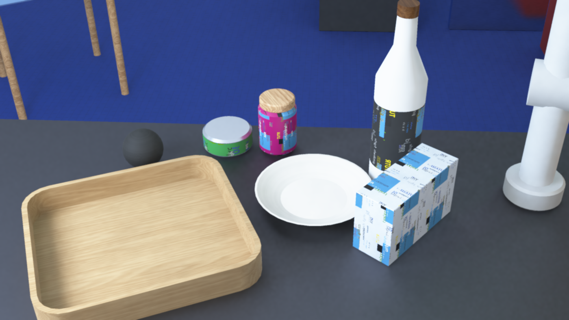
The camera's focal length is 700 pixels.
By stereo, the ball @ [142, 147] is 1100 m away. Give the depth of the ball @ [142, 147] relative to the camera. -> About 1115 millimeters, going by the photo. Is 1100 m a typo?
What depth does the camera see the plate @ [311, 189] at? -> 1100 millimeters
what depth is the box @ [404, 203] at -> 918 millimeters
